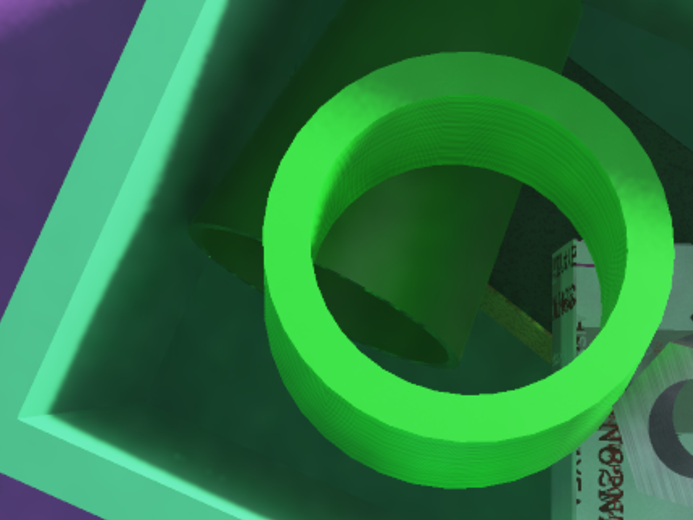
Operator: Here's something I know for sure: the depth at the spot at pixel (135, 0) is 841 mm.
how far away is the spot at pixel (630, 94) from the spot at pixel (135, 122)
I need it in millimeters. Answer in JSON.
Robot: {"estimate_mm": 285}
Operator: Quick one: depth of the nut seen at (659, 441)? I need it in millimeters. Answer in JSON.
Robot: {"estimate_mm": 639}
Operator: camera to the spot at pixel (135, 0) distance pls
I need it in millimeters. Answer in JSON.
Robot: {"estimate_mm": 841}
